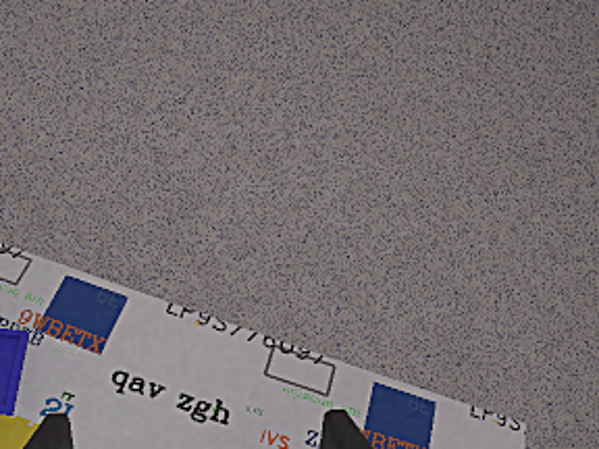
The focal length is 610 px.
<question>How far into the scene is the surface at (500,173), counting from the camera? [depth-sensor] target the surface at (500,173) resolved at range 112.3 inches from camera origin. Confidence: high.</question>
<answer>Depth: 112.3 inches.</answer>
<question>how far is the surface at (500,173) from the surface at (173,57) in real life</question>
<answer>It comes to 65.6 inches.</answer>
